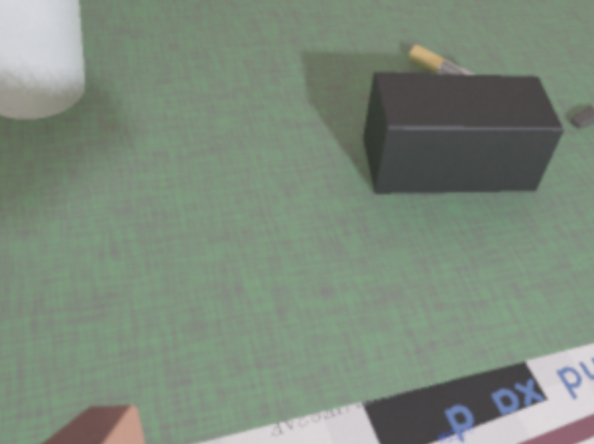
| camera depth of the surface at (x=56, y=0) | 13 inches. |
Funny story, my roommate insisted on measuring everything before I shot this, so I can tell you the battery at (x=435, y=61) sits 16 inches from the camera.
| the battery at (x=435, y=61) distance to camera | 16 inches. |
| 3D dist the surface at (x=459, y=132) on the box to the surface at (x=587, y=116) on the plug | 4.9 inches. |
